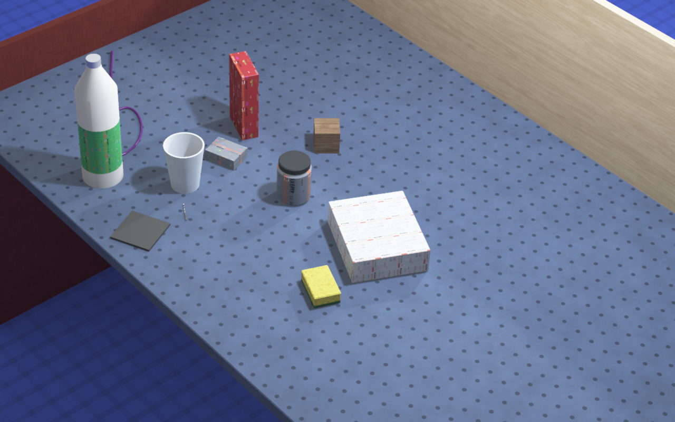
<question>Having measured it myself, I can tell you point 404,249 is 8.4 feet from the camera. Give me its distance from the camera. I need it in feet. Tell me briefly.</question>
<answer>According to the information above, 8.4 feet.</answer>
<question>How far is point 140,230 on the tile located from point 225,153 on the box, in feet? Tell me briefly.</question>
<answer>It comes to 0.8 feet.</answer>
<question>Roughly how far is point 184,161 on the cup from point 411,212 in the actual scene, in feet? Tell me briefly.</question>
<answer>It comes to 1.4 feet.</answer>
